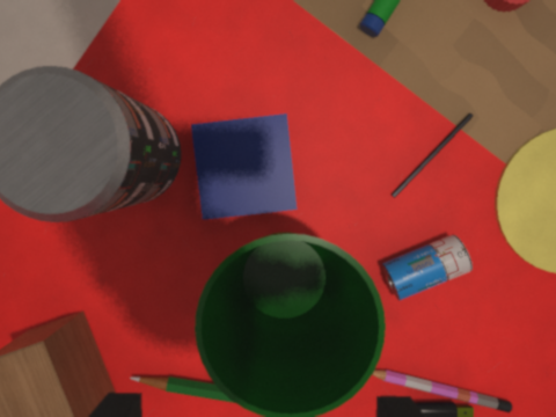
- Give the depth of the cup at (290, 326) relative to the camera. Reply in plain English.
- Somewhere near 31.1 centimeters.
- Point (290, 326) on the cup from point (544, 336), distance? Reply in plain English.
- ~17.6 centimeters
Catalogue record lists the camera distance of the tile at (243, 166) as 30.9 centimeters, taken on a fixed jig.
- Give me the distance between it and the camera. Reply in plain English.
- From what you told me, 30.9 centimeters.
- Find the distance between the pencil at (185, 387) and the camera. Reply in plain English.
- 32 centimeters from the camera.
